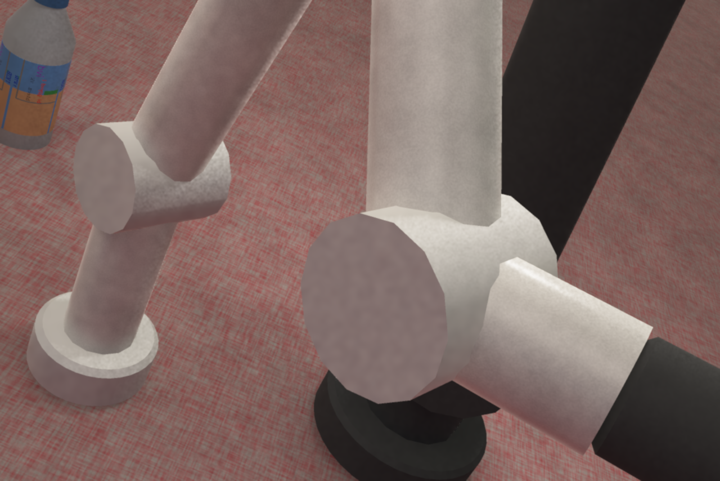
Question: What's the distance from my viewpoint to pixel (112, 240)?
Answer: 51.4 cm.

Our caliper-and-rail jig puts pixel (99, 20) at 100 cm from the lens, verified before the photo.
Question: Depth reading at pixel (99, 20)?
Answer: 100 cm.

